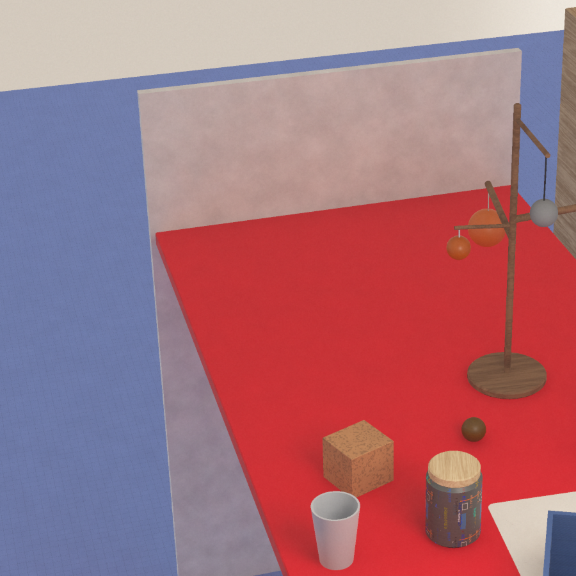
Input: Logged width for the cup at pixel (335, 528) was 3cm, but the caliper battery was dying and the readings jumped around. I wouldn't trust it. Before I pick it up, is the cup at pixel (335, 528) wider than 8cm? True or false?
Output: false
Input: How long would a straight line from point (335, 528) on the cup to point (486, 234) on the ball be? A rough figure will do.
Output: 70cm
